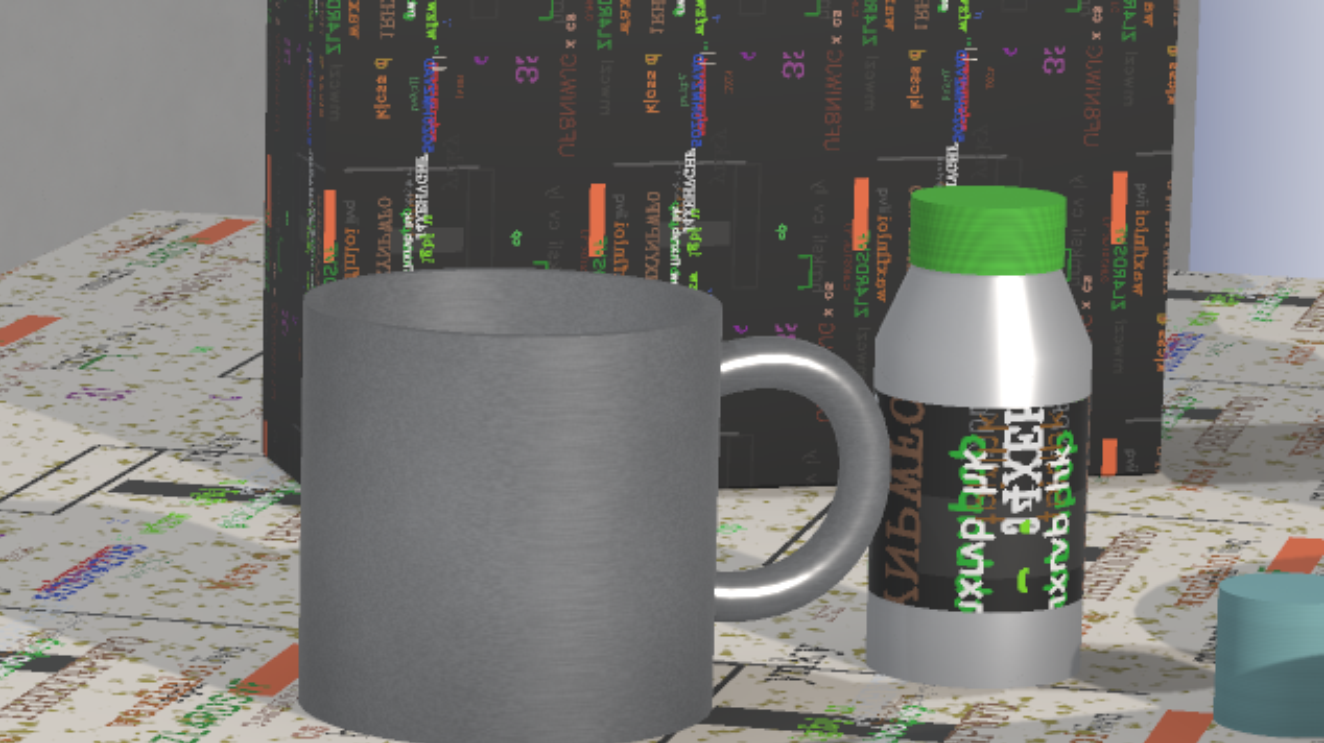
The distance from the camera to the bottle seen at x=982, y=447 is 121 centimetres.
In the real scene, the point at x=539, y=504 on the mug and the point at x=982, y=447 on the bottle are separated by 10 centimetres, point to point.
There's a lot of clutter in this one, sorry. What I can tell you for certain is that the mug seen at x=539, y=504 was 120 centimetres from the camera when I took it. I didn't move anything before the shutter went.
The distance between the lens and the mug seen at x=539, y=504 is 120 centimetres.
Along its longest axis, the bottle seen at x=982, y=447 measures 10 centimetres.
